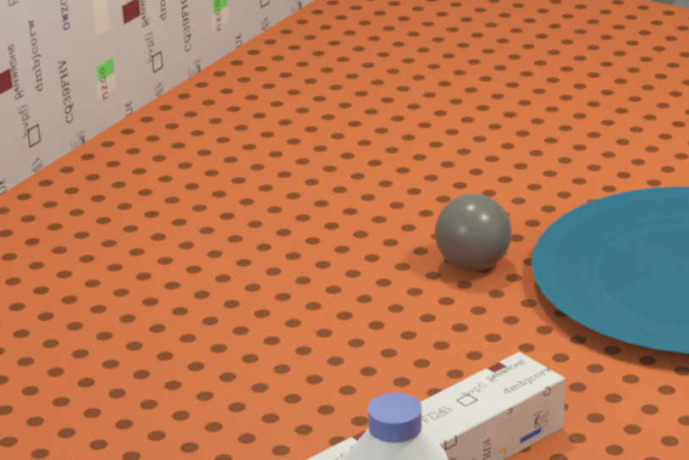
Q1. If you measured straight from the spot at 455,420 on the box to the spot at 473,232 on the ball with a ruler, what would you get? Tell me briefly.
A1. Around 23.4 cm.

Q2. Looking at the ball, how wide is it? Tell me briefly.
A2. It's about 5.5 cm across.

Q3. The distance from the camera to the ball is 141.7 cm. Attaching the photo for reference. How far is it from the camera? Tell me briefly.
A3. 141.7 cm, going by the figure you gave.

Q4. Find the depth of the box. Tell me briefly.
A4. 122.1 cm.

